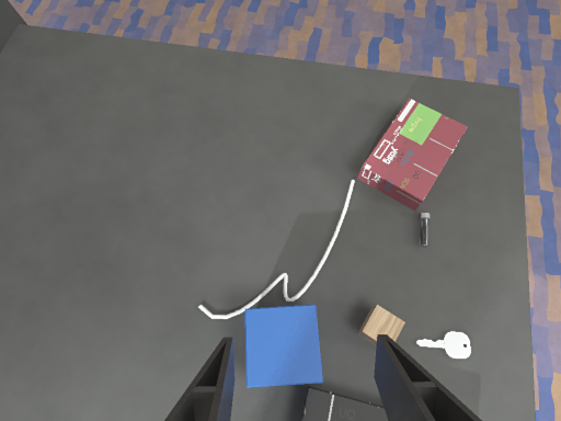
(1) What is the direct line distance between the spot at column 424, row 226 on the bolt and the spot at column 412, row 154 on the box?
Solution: Just about 83 mm.
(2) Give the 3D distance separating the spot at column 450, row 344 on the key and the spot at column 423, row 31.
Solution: Around 1402 mm.
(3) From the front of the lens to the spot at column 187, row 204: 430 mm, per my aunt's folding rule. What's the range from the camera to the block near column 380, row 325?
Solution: 342 mm.
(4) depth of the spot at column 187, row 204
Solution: The depth is 430 mm.
